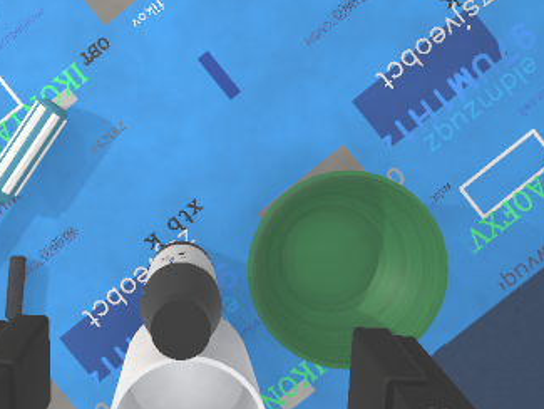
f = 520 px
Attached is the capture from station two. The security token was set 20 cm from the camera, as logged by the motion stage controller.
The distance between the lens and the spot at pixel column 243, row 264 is 38.5 cm.
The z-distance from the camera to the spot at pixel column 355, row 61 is 38.5 cm.
